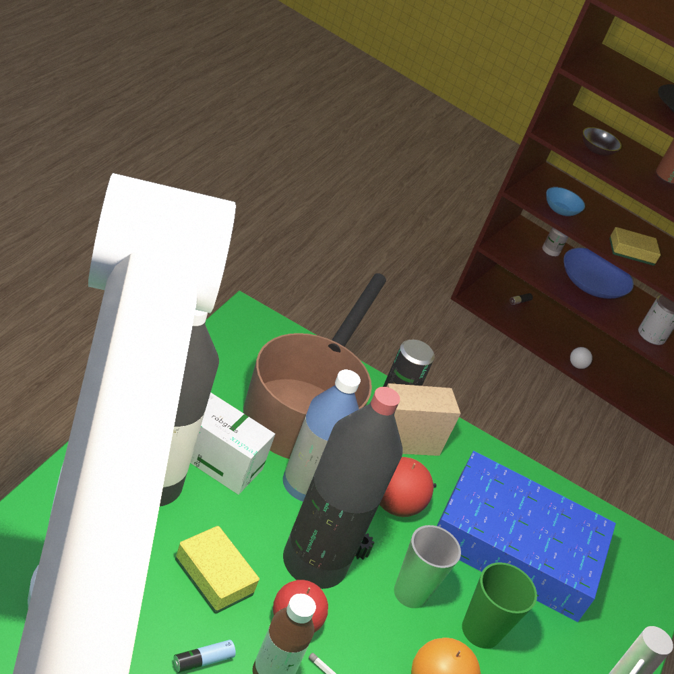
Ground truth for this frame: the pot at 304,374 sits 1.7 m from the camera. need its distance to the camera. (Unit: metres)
1.7

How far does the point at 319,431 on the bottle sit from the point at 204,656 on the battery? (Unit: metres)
0.32

